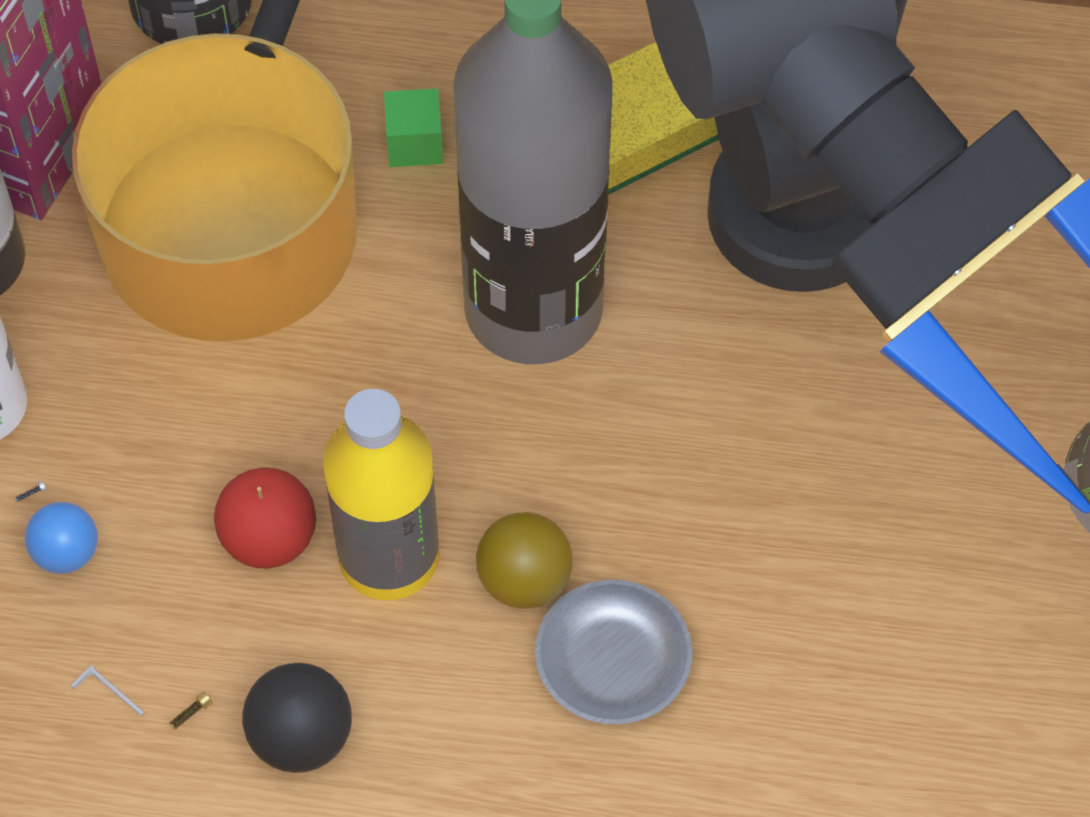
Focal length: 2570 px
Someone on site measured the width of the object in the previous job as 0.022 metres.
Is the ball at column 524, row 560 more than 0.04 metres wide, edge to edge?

Yes.

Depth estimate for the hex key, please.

1.49 metres.

